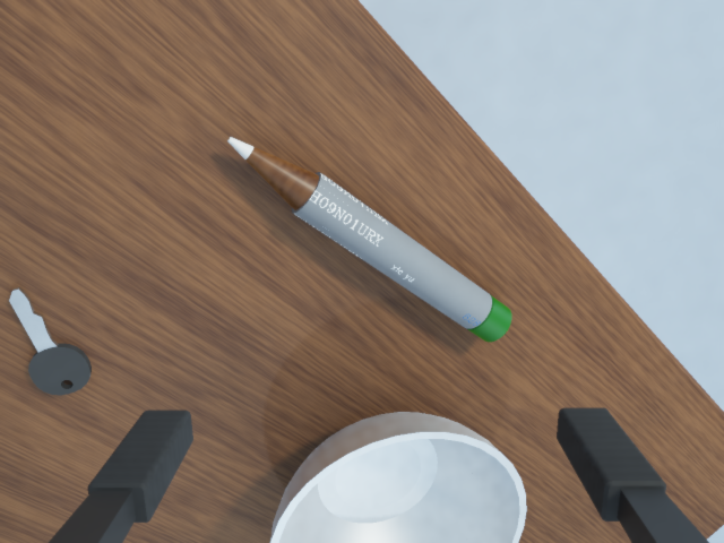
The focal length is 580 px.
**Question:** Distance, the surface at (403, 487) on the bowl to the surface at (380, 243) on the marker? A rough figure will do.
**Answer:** roughly 13 cm

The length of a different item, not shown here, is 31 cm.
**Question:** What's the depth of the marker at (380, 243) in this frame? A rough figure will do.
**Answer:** roughly 21 cm

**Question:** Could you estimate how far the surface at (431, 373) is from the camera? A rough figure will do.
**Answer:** roughly 26 cm

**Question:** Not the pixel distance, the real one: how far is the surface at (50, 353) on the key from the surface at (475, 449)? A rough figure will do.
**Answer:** roughly 17 cm

